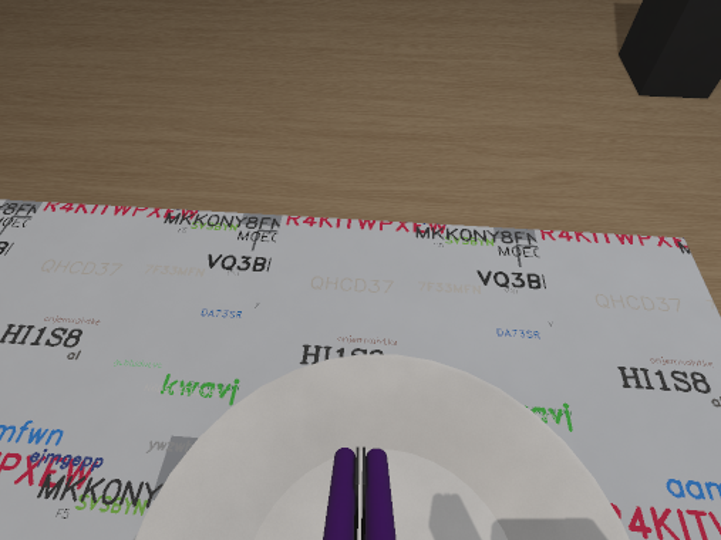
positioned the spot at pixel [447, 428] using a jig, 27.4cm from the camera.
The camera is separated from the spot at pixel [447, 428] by 27.4cm.
